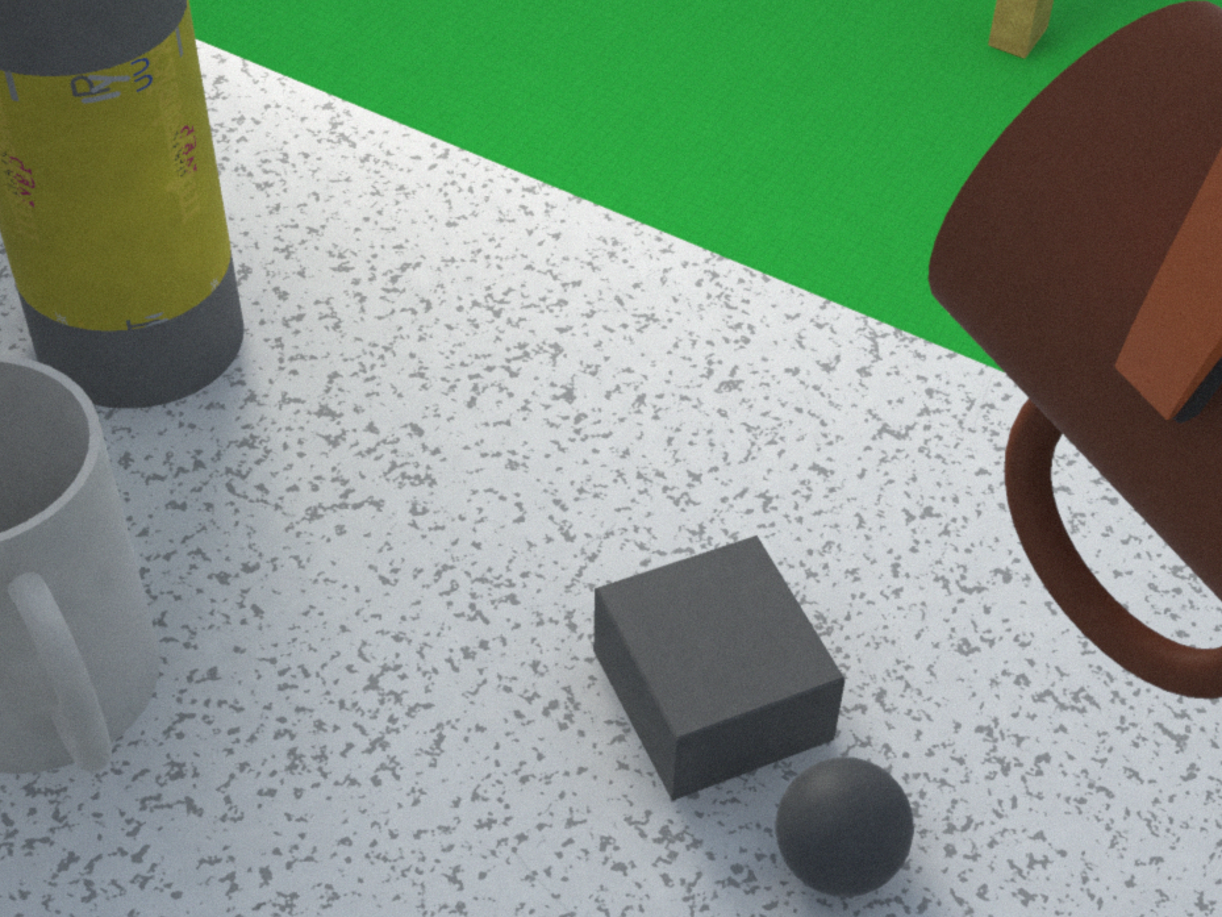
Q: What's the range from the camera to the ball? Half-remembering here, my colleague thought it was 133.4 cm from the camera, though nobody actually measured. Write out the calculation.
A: Actual size ≈ 4.1 cm
Edge pixels: (776, 826), (913, 826)
Size in the image = 913 - 776 = 137 px
Focal length ≈ 1970 px
Depth = focal length · actual size / size in the image = 1970 · 4.1 / 137 = 59.0 cm
